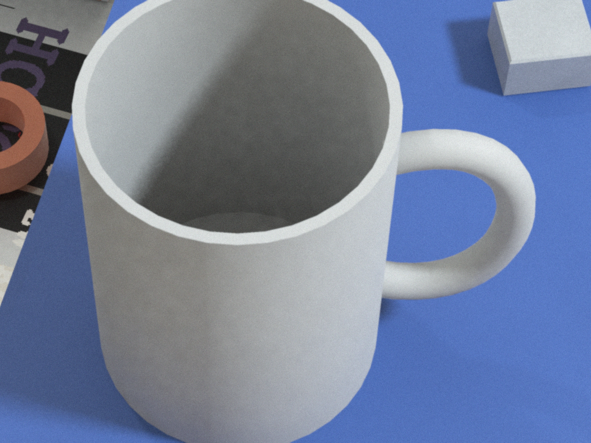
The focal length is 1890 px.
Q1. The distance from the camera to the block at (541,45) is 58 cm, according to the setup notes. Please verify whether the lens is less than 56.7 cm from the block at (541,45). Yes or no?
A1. no

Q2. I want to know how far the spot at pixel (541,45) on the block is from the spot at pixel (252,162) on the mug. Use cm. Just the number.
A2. 10.5

